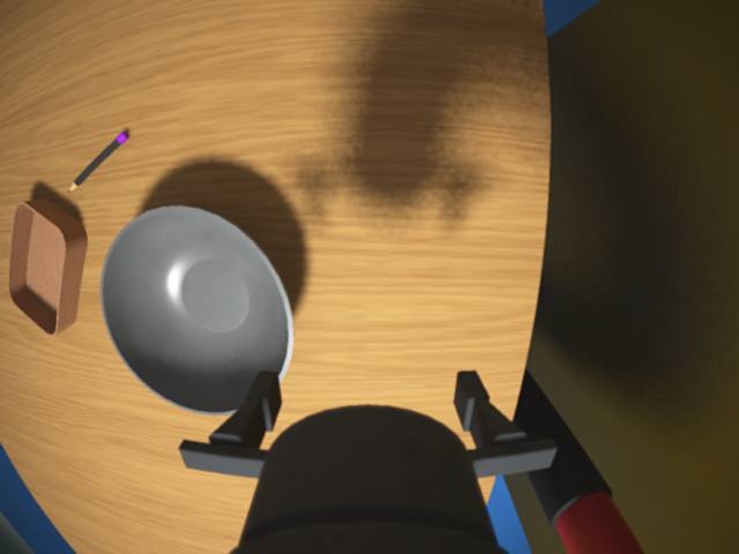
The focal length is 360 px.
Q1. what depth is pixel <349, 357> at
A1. 279 mm

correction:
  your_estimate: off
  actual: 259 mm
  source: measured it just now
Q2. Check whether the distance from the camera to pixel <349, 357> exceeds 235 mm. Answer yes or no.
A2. yes

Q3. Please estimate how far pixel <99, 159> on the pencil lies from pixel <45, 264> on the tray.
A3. 129 mm

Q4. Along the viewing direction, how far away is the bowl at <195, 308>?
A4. 246 mm

